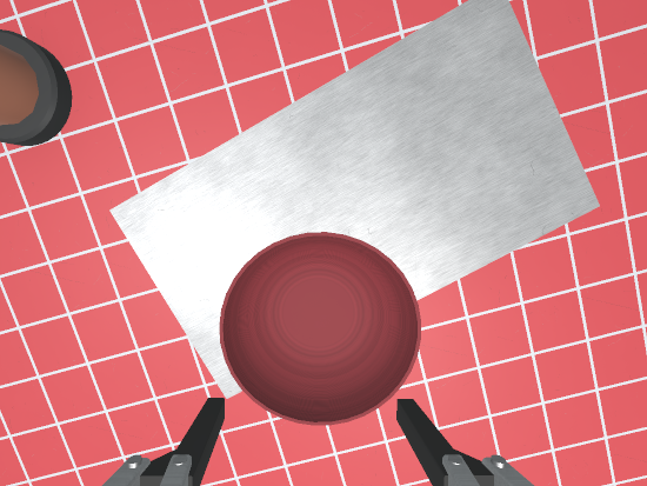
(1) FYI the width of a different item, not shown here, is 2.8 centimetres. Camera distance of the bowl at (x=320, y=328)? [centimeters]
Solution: 32 centimetres.
